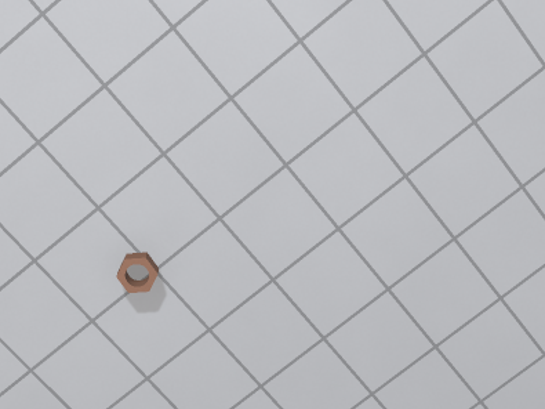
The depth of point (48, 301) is 24.1 centimetres.
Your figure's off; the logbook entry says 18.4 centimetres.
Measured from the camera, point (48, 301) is 18.4 centimetres away.
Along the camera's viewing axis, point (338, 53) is 17.5 centimetres out.
